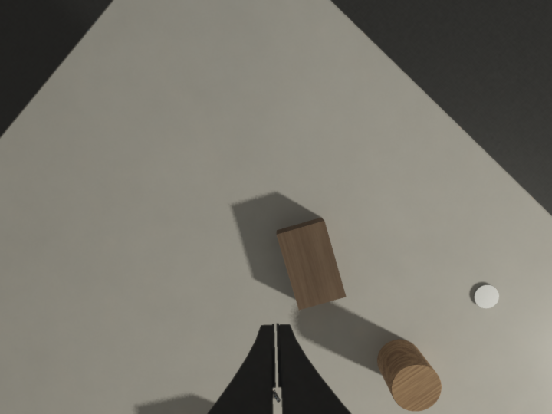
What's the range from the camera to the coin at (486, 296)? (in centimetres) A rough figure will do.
28 cm
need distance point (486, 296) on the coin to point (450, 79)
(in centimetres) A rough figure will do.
93 cm
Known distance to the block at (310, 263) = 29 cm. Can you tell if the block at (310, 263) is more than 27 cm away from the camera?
yep
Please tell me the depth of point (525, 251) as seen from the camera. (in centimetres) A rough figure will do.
31 cm
